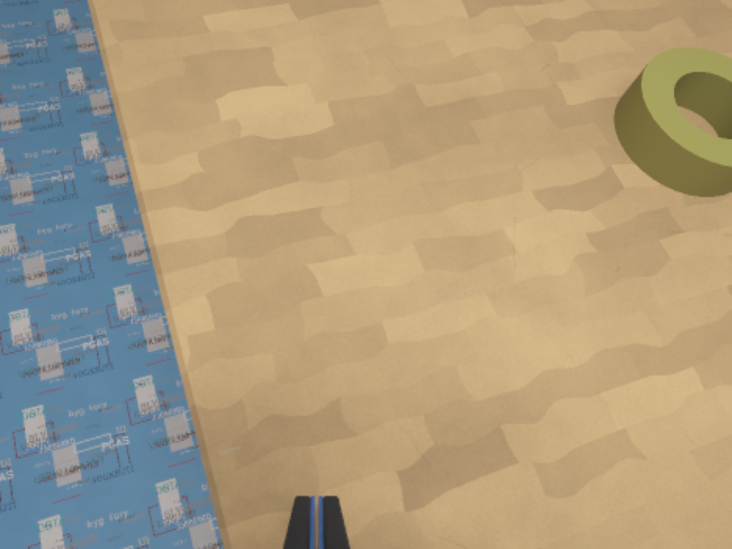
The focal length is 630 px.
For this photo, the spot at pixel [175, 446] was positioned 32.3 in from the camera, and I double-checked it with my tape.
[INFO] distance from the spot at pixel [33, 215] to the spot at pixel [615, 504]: 38 in.
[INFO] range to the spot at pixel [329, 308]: 6.7 in.
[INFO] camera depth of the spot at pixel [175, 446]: 32.3 in.
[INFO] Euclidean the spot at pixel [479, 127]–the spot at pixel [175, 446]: 28.8 in.
